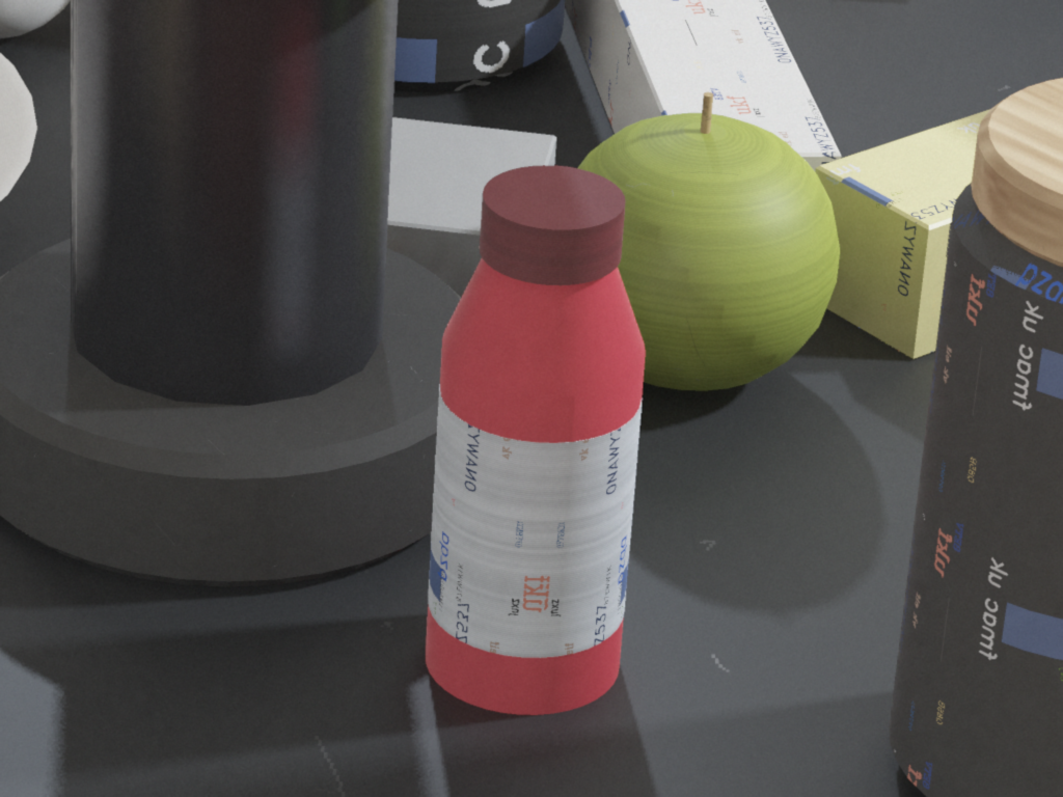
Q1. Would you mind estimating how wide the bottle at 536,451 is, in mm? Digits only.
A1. 43

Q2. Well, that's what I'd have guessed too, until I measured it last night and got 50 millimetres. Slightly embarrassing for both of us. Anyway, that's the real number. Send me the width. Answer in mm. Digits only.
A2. 50

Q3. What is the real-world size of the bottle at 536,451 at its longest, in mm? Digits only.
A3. 142

